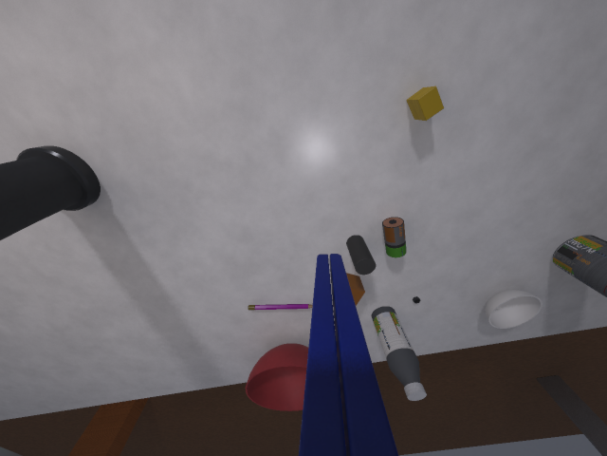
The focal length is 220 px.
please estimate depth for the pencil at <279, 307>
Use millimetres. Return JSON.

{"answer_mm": 453}

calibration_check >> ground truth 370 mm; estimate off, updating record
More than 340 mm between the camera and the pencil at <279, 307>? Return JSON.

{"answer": true}

